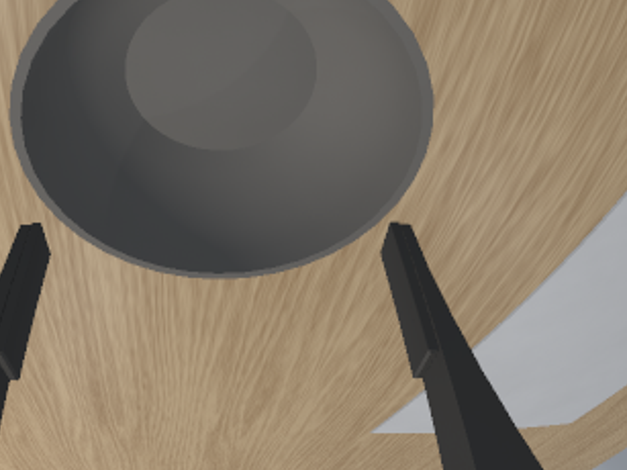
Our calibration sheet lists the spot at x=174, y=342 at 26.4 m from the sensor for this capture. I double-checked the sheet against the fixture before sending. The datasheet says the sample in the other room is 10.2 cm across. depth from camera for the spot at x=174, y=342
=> About 26.4 cm, going by the photo. Is 26.4 m a typo?
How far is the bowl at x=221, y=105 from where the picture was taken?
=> The depth is 15.7 cm.
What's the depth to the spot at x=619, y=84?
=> The camera is 17.6 cm from the spot at x=619, y=84.
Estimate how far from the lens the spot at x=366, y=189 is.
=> Estimated at 15.8 cm.
